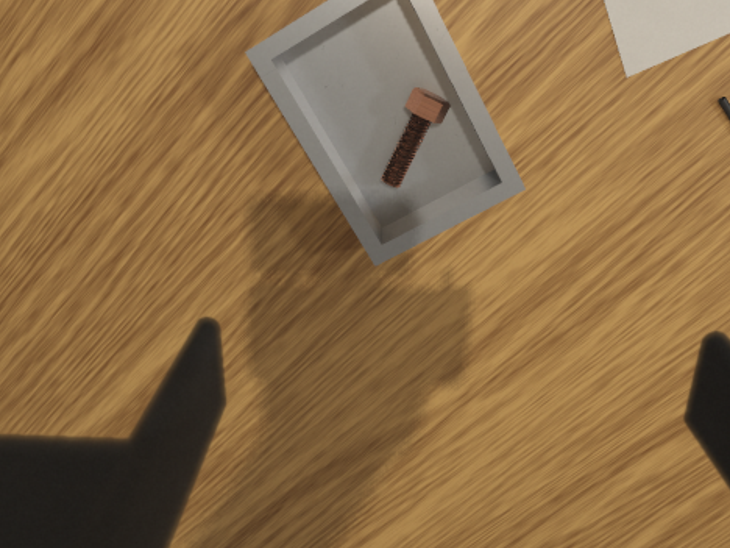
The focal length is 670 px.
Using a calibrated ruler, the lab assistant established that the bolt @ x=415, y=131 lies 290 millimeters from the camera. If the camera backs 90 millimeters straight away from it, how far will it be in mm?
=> 380 millimeters
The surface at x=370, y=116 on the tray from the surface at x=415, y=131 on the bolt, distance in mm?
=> 23 millimeters
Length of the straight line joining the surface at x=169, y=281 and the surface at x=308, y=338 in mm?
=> 76 millimeters
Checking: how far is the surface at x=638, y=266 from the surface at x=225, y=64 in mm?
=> 216 millimeters
